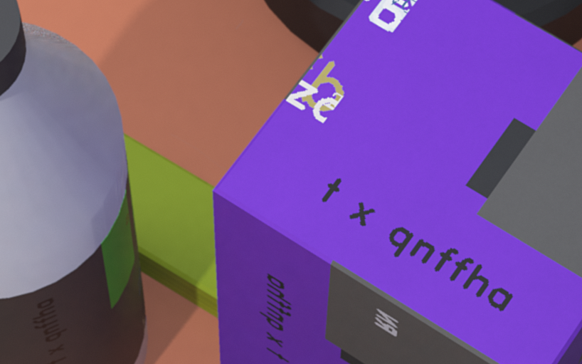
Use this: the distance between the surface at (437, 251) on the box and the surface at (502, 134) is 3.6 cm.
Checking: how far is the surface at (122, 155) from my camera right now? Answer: 61.1 cm.
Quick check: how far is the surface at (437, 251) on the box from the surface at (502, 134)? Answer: 3.6 cm.
